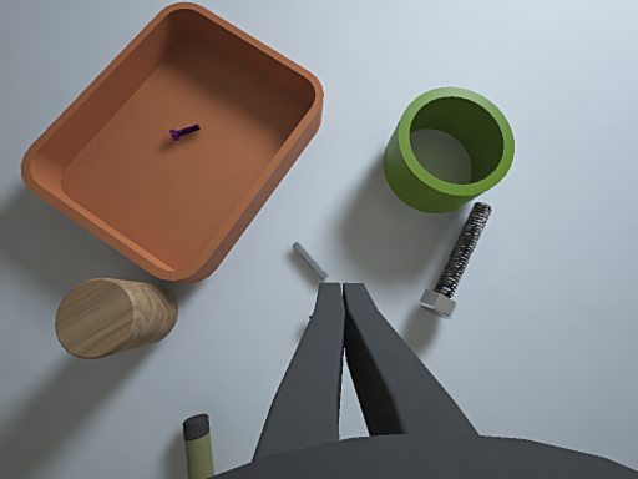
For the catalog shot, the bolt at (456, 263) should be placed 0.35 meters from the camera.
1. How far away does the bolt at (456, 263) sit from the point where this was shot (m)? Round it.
0.25
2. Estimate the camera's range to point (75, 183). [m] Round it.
0.27
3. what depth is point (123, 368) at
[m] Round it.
0.24
